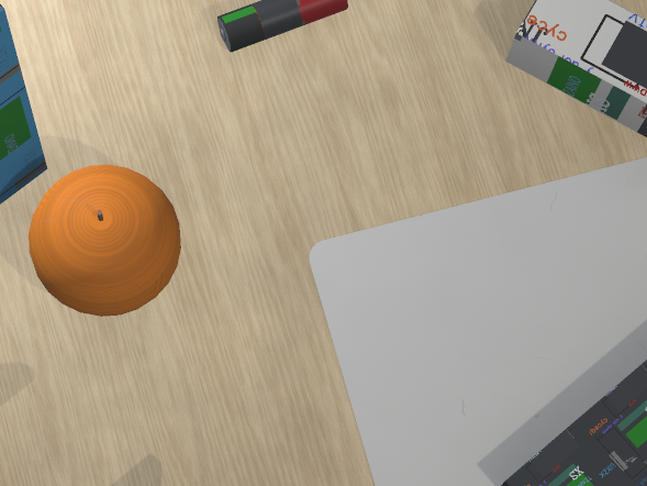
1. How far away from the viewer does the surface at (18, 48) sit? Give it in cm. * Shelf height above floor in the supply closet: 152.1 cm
101.1 cm
